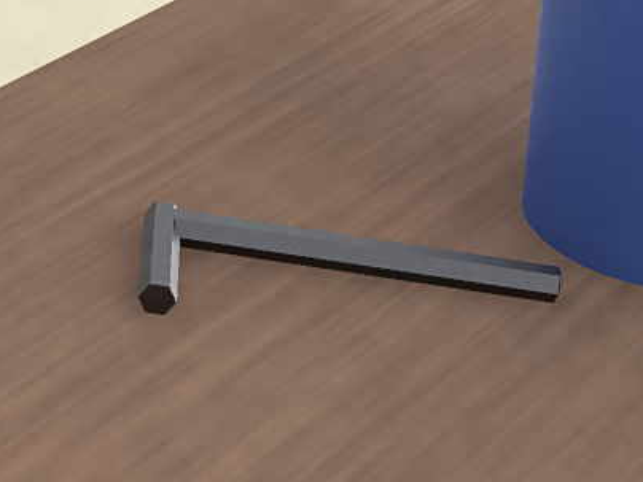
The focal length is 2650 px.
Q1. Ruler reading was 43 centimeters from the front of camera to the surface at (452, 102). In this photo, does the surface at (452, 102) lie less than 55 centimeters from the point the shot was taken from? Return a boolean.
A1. true

